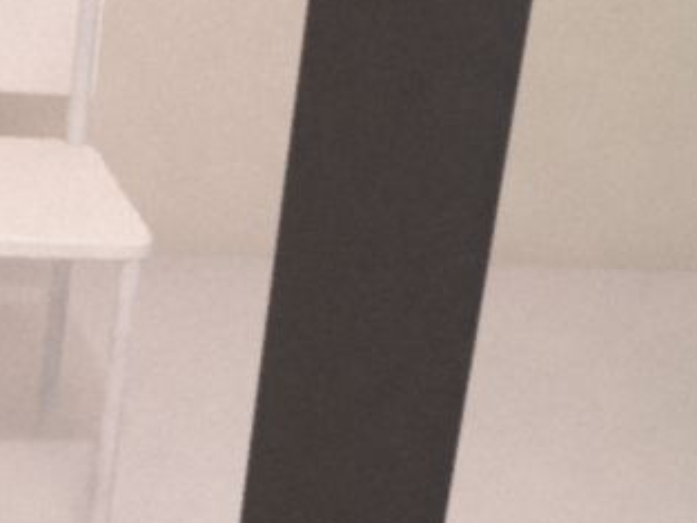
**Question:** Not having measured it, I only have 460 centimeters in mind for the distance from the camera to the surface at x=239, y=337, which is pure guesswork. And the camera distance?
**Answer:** It's roughly 336.8 centimeters from the lens.

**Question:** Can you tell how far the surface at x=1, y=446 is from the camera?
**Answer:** I'd estimate 282.5 centimeters.

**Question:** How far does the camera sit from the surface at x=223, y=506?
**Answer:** Roughly 274.4 centimeters from the viewpoint.

